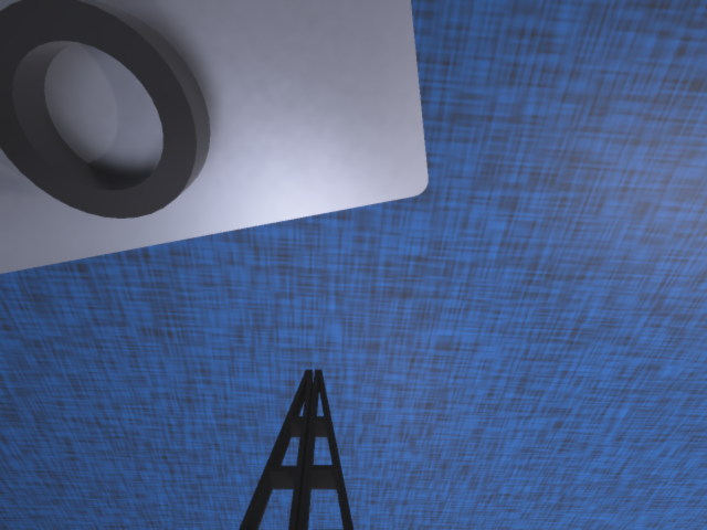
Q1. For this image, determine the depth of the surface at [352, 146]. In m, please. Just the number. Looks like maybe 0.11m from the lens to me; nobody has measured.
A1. 0.235

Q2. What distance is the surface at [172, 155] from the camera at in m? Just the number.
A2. 0.213

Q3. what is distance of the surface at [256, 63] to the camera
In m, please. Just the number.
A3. 0.212

